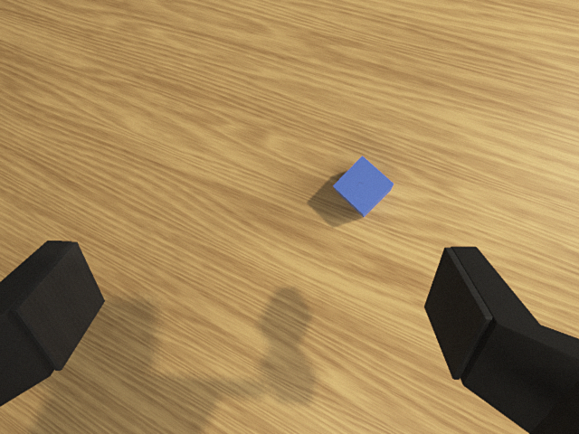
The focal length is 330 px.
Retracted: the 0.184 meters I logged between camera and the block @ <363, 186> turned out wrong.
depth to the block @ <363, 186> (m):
0.154
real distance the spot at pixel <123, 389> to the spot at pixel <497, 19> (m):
0.289
